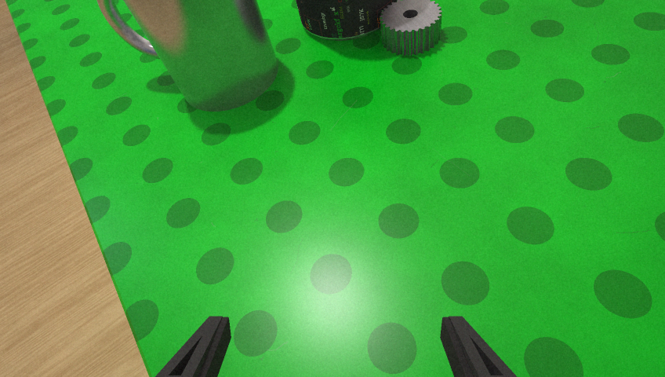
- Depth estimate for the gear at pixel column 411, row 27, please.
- roughly 24.2 centimetres
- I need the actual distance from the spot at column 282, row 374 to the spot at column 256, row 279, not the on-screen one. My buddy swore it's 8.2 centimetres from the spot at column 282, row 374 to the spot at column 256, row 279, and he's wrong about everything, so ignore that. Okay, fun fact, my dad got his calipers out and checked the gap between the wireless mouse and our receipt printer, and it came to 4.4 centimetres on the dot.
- roughly 4.4 centimetres
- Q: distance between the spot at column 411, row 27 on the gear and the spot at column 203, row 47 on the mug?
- roughly 12.6 centimetres
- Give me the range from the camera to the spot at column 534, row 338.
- roughly 14.6 centimetres
